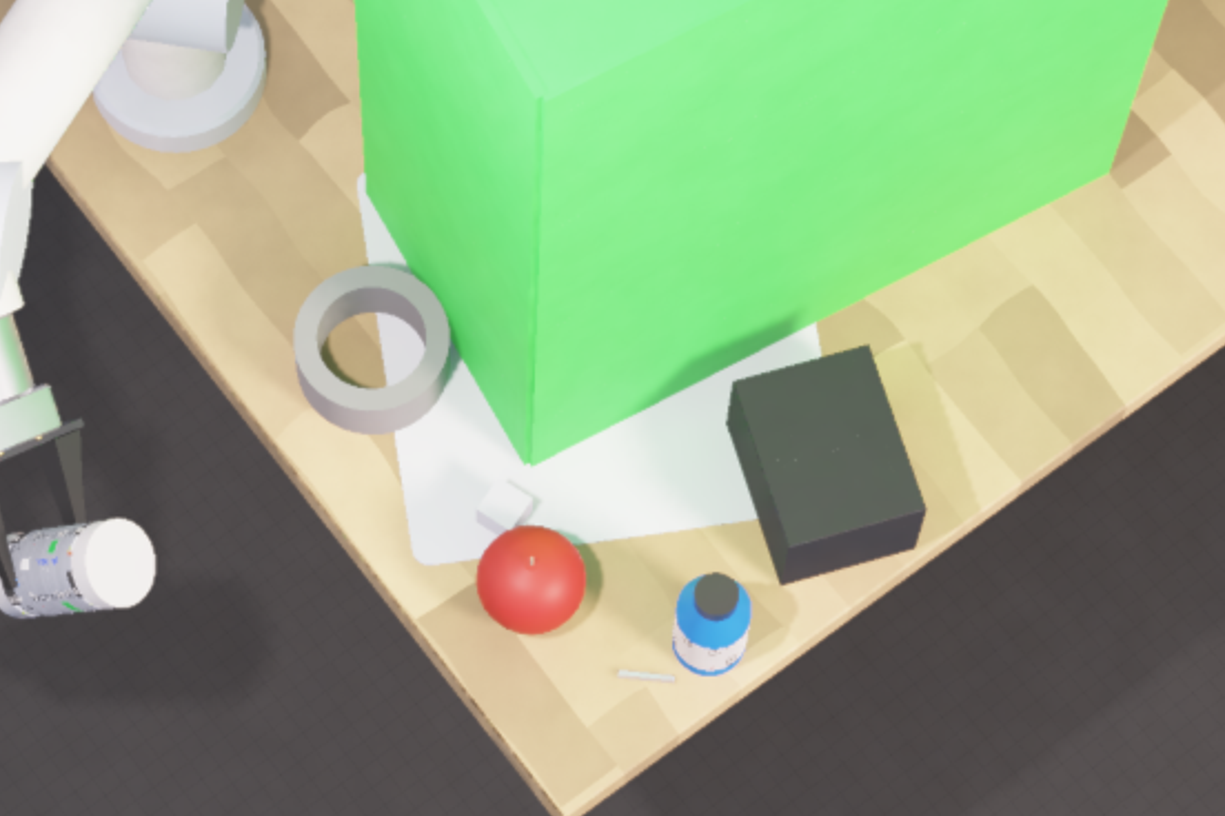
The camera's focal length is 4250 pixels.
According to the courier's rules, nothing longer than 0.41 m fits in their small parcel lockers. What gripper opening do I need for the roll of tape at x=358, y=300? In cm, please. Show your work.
Distance ≈ 293.2 cm
Endpoints: (296, 350), (449, 350)
Size in pixels = 449 - 296 = 153 px
True size = distance * size in pixels / focal length = 293.2 * 153 / 4250 = 10.6 cm
